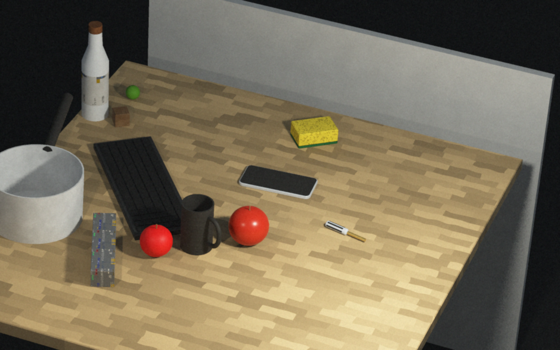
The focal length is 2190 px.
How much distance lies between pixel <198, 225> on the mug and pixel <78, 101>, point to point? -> Estimated: 188 centimetres.
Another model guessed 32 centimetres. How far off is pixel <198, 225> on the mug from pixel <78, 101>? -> About 188 centimetres apart.
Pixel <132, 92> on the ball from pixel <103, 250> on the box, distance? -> They're about 63 centimetres apart.
